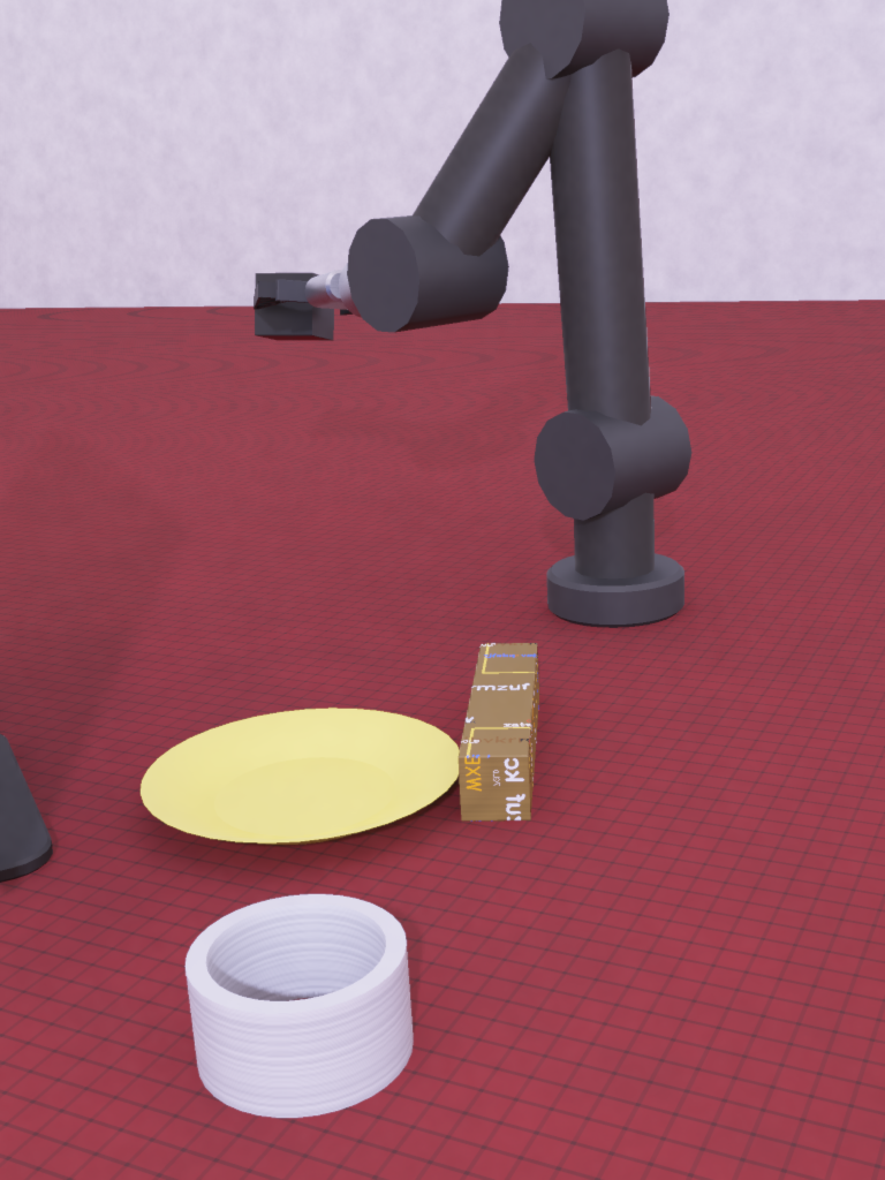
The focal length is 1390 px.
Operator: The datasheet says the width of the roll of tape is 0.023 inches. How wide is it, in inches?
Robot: It looks closer to 3.5 inches, so I'd double-check that 0.023 inches.
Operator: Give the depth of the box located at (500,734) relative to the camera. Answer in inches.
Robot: The camera is 32 inches from the box located at (500,734).
